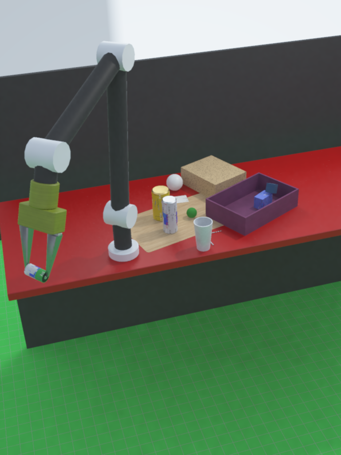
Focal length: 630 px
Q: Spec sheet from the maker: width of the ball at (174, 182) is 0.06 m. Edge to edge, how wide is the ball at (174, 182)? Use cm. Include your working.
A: Physical span = 6.0 cm, as given
No estimate is needed, so the answer is 6.0 cm.
